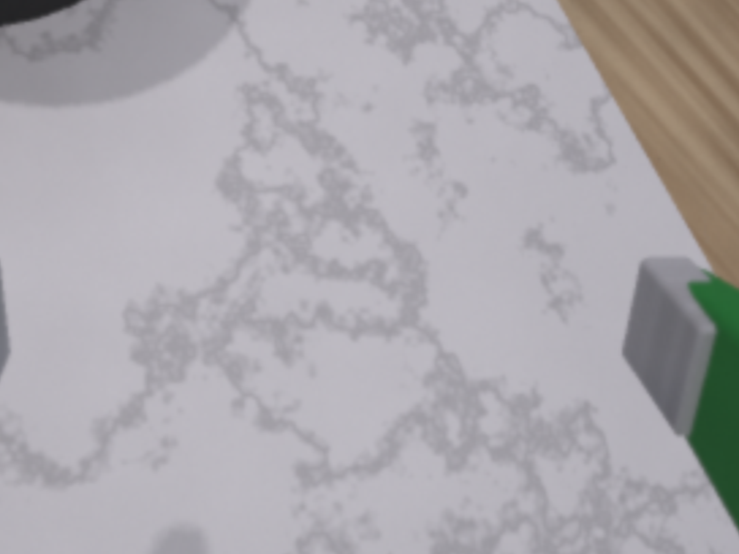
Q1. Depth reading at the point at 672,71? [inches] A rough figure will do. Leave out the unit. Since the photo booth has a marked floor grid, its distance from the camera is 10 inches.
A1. 10

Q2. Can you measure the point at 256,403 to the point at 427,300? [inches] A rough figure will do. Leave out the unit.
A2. 2

